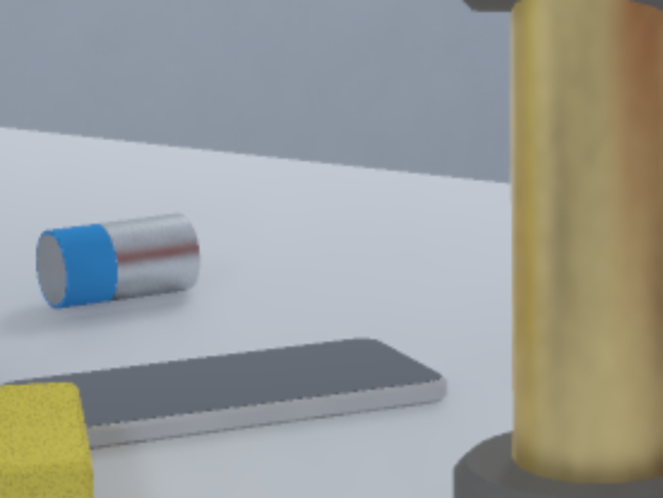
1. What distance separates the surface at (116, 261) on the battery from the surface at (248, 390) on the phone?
From the surface at (116, 261) on the battery to the surface at (248, 390) on the phone it is 17.3 cm.
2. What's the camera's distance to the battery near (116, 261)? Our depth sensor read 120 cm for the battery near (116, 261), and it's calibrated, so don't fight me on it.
The z-distance from the camera to the battery near (116, 261) is 120 cm.
